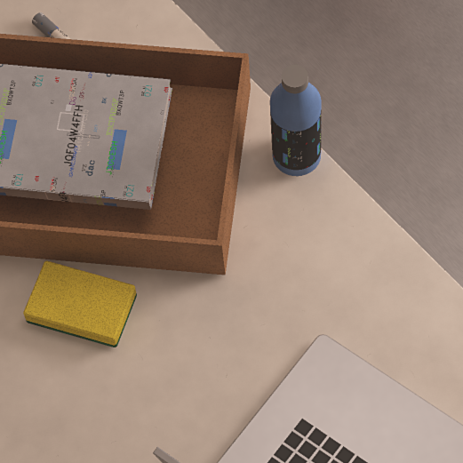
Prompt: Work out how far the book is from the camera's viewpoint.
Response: 2 meters

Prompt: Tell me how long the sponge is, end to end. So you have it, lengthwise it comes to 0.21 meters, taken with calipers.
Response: 0.21 meters

